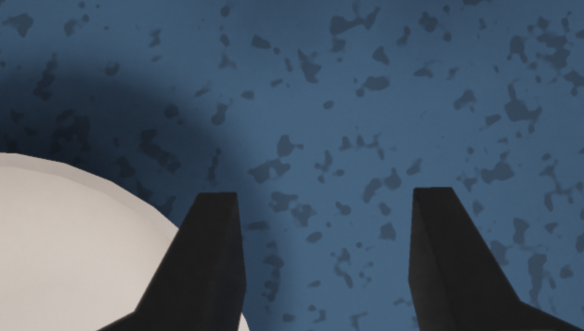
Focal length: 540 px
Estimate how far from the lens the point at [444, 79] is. about 148 millimeters
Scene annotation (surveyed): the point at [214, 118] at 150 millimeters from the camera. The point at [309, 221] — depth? about 150 millimeters
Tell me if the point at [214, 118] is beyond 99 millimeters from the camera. yes
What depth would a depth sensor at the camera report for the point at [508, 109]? about 145 millimeters
